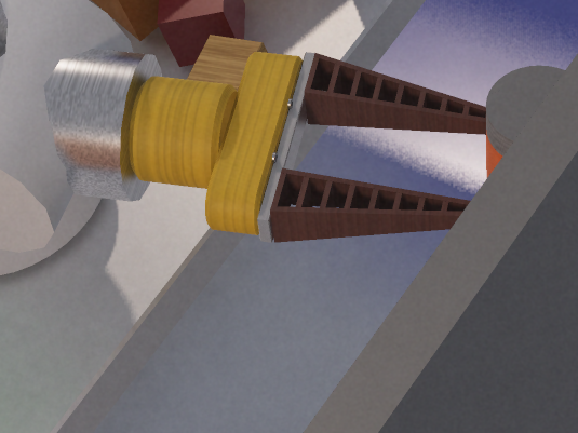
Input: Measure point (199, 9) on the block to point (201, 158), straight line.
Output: Around 21.4 cm.
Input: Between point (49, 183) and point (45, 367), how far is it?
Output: Around 16 cm.
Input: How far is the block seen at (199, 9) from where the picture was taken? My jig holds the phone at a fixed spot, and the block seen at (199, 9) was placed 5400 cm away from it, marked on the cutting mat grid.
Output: 5400 cm can't be right. It looks like about 114.4 cm.
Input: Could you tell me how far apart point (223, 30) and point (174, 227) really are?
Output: Around 12.3 cm.
